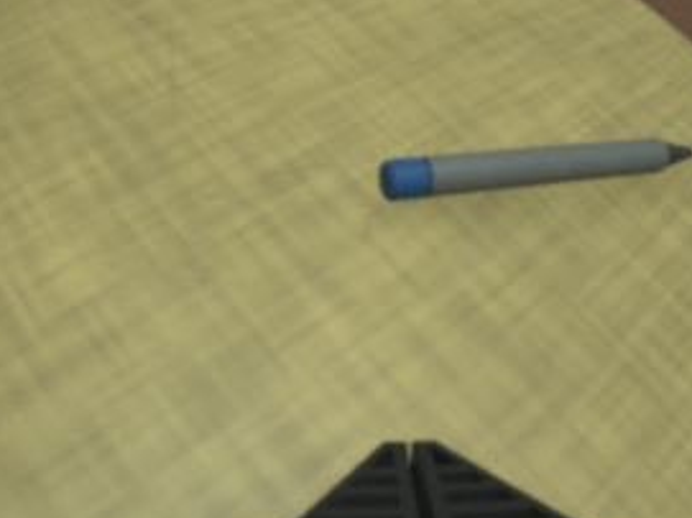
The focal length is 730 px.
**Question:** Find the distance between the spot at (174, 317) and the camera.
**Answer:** It's about 14.4 cm away.

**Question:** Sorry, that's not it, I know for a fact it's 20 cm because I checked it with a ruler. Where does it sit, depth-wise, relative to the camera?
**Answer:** 20 cm from the camera.

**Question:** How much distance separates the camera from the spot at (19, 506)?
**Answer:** That's 16.3 cm.

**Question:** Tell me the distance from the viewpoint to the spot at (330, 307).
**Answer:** The depth is 21.1 cm.

